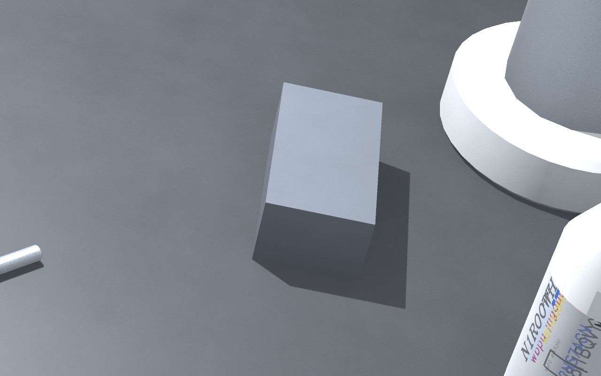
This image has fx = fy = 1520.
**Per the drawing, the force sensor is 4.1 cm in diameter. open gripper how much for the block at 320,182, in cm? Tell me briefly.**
The span of the block at 320,182 from edge to edge is 5.4 cm.

